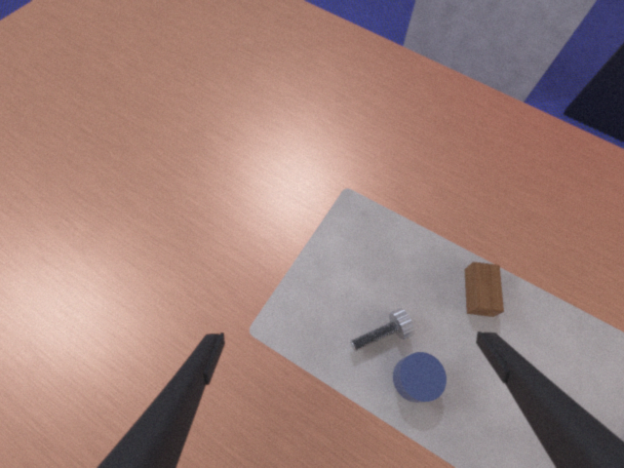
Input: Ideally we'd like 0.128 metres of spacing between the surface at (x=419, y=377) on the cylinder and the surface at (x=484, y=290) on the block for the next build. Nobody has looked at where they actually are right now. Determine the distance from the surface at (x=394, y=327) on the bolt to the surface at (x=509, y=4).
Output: 1.478 metres
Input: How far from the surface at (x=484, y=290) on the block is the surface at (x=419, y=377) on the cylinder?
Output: 0.114 metres
